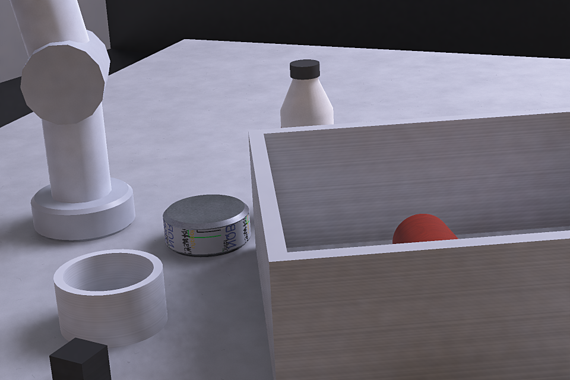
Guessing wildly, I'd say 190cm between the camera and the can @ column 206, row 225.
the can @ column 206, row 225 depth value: 105cm
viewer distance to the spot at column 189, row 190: 124cm
